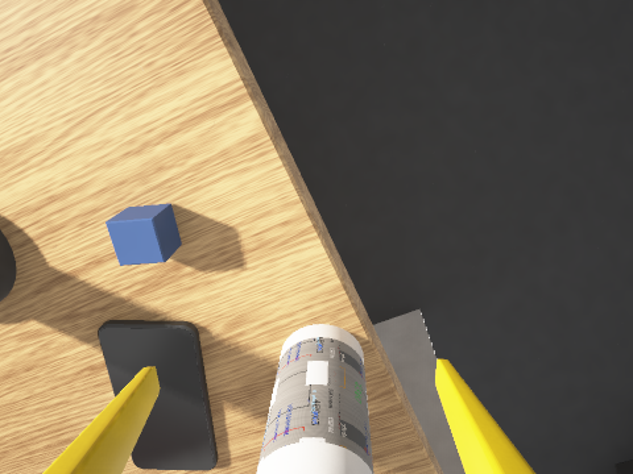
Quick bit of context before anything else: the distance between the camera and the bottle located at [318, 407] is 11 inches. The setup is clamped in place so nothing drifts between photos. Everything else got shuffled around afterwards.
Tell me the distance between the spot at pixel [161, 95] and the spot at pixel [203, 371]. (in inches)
10.1

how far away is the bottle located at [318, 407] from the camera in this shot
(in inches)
11

